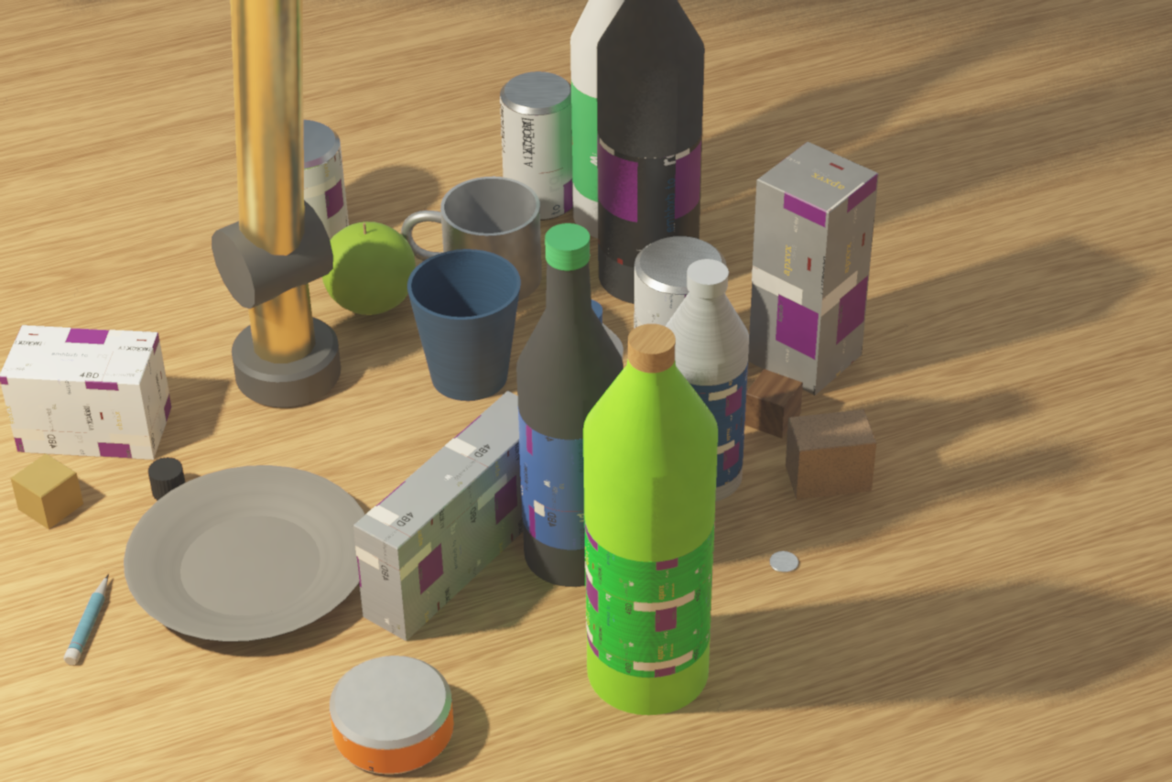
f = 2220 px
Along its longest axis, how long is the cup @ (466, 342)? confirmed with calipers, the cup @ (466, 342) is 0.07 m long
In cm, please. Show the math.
Physical size ≈ 7.0 cm (given)
No estimate is needed, so the answer is 7.0 cm.
